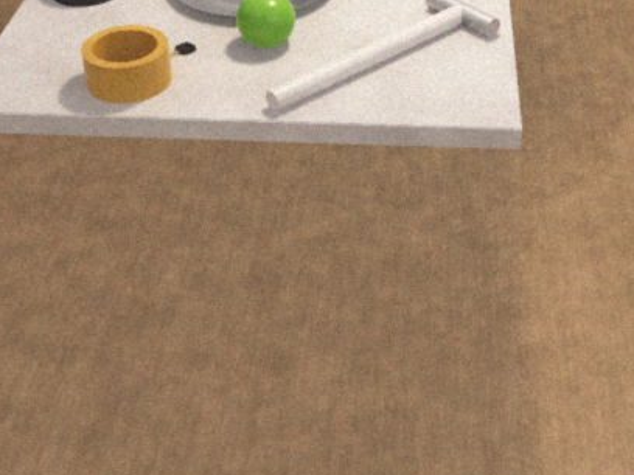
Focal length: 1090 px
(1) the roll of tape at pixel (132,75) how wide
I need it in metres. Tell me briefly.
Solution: Just about 0.1 m.
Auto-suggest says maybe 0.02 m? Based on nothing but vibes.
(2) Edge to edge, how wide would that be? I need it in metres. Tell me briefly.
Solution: That'd be about 0.1 m.
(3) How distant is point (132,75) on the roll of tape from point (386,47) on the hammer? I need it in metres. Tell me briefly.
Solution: Just about 0.3 m.
